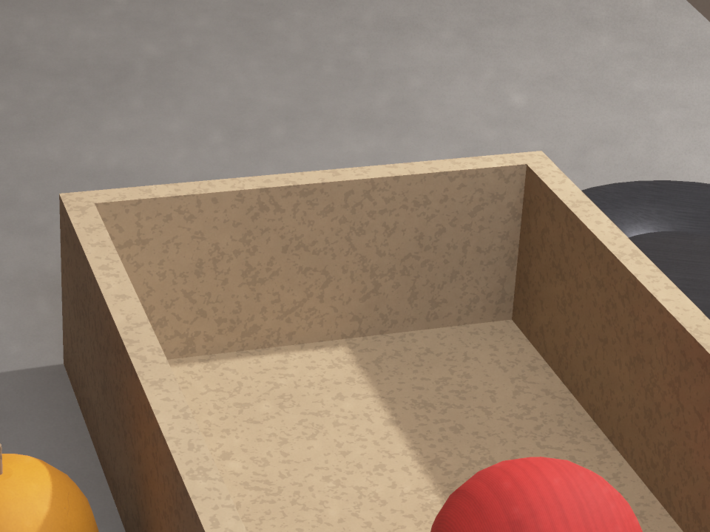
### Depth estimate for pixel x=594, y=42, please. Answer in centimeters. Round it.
113 centimetres

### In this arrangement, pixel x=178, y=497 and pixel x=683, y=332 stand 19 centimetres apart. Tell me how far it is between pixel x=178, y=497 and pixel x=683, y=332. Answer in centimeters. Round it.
19 centimetres

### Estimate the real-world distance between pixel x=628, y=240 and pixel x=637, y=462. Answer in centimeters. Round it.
8 centimetres

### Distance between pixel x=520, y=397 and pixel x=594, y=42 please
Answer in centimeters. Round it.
42 centimetres

